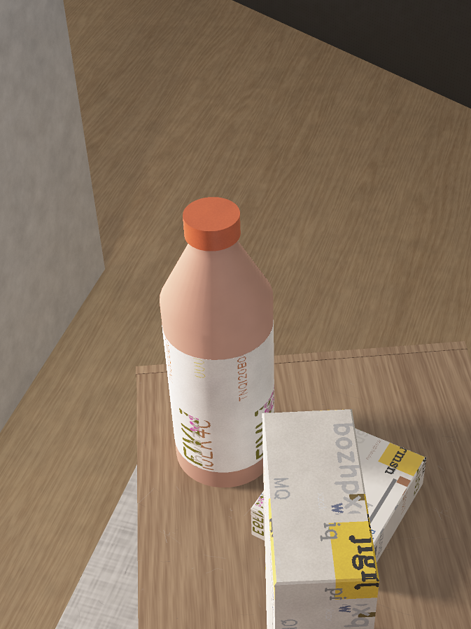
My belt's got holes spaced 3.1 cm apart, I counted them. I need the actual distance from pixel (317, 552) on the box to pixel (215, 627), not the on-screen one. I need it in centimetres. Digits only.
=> 19.5
